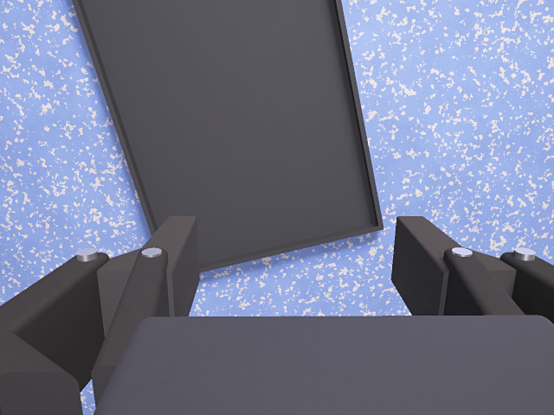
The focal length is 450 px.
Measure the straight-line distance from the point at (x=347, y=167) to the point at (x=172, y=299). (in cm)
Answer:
32
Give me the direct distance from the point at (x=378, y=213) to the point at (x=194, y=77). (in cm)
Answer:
20
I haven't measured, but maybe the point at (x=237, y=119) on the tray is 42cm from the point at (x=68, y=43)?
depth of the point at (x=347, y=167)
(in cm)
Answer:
41
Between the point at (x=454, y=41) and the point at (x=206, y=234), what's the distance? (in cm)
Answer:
27
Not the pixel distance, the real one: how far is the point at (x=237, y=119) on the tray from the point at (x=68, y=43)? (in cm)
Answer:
15
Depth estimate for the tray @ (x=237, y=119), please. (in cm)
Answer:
39
